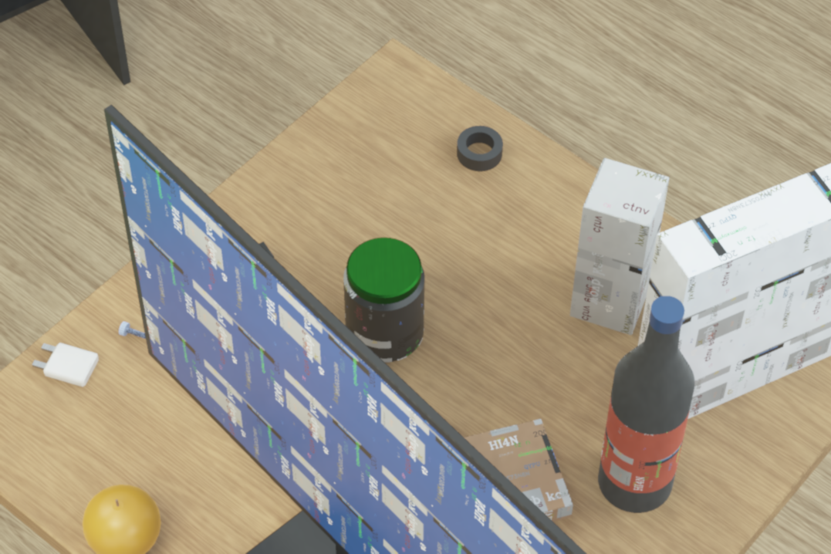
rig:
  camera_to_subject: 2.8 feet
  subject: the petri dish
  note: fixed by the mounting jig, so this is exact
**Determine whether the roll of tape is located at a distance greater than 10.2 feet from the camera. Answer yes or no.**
no

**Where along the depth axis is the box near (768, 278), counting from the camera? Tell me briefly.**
6.2 feet.

